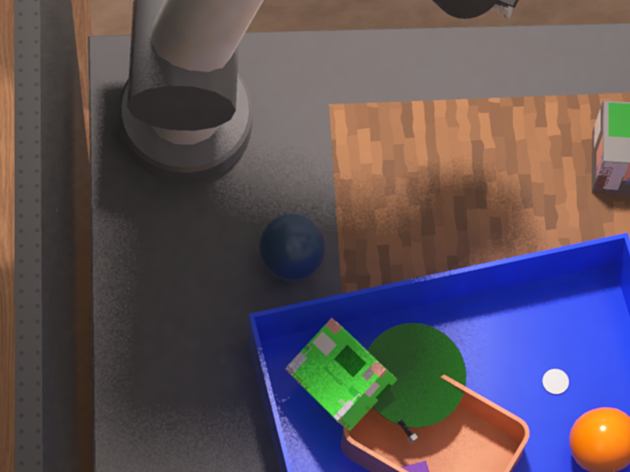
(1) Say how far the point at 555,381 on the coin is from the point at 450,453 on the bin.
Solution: 13cm
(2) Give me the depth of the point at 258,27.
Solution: 307cm
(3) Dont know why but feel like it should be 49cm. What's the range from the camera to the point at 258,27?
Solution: 307cm
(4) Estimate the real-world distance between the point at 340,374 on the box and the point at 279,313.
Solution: 9cm
